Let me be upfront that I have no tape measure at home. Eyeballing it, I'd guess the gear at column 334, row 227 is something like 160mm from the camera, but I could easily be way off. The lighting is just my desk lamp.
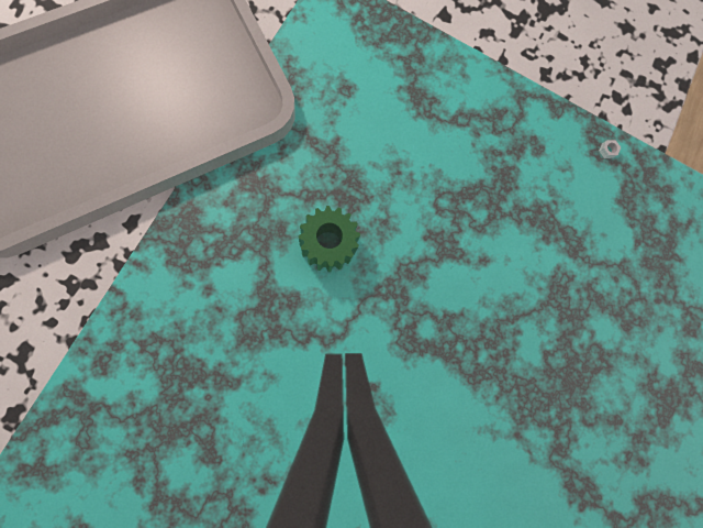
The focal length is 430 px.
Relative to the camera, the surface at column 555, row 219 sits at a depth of 263mm.
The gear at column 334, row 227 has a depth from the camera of 235mm.
